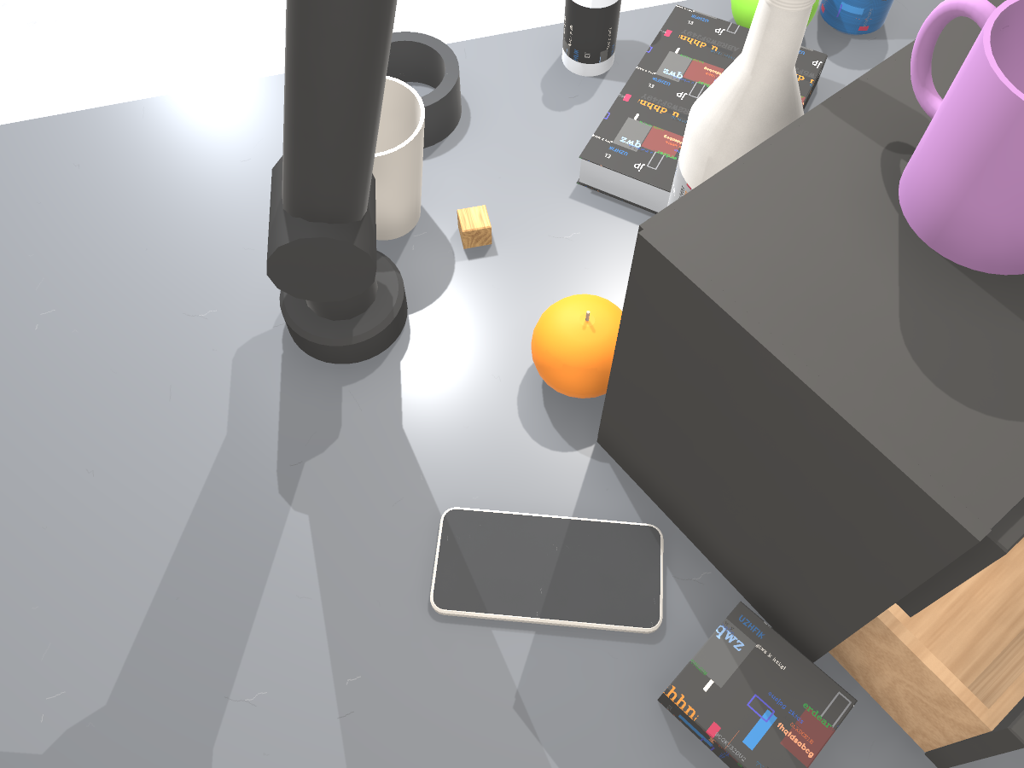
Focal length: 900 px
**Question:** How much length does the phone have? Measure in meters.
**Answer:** 0.156 m

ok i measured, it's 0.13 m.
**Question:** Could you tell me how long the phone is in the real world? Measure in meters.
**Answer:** 0.13 m

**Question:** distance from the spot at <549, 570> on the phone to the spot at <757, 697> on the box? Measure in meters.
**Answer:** 0.129 m

